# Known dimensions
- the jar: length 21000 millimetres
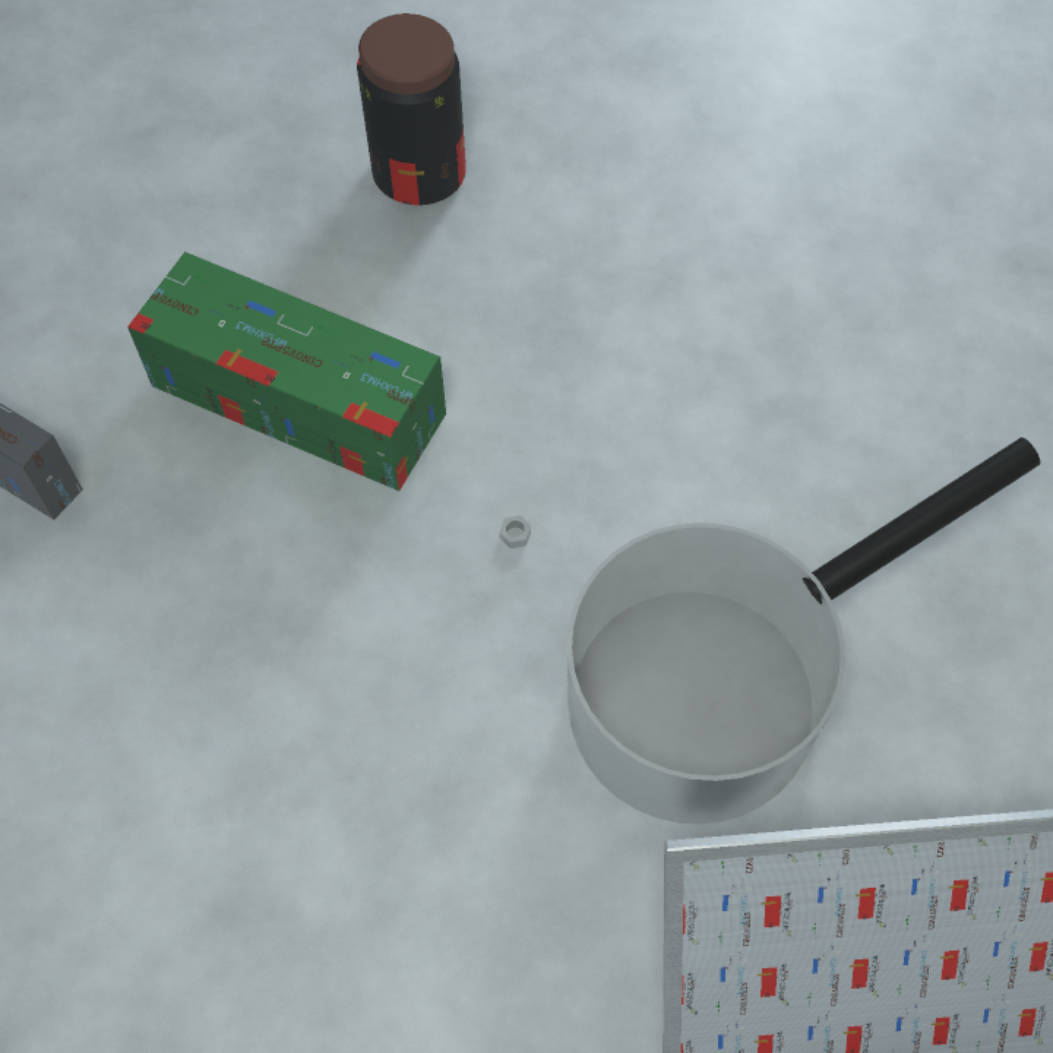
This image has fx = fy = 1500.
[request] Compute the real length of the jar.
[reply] About 143 millimetres, going by the photo. Is 21000 millimetres a typo?
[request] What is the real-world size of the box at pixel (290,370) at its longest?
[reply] About 210 millimetres
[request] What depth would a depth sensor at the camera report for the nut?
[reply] About 1040 millimetres
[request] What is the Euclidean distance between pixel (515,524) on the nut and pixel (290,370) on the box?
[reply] About 183 millimetres
